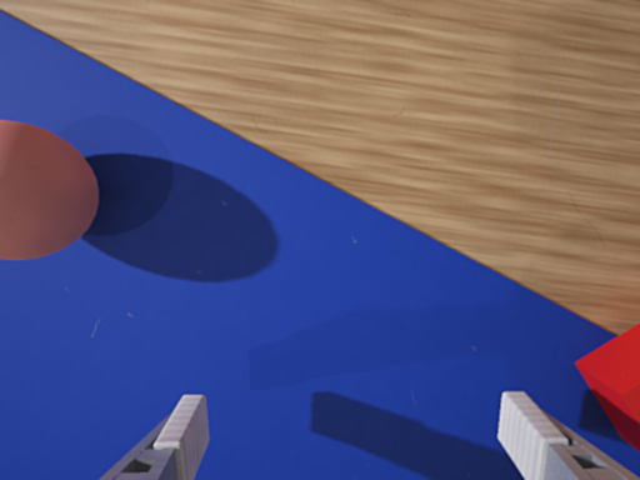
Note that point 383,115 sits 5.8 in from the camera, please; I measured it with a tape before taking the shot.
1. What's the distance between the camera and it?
5.8 in
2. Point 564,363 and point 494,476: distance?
roughly 2.6 in
